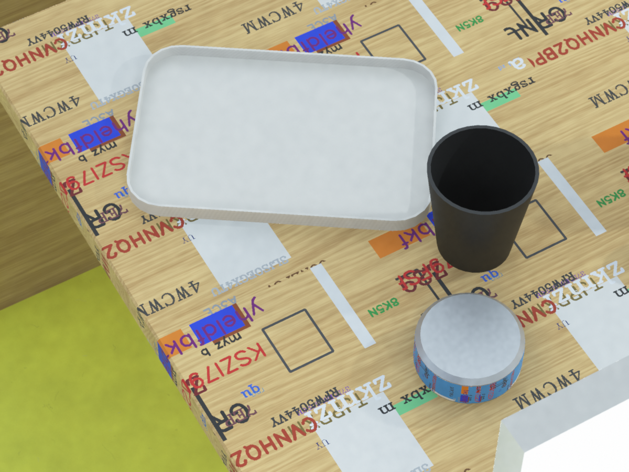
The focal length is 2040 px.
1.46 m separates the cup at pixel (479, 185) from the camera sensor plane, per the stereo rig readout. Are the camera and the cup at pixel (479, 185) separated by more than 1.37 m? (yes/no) Yes.
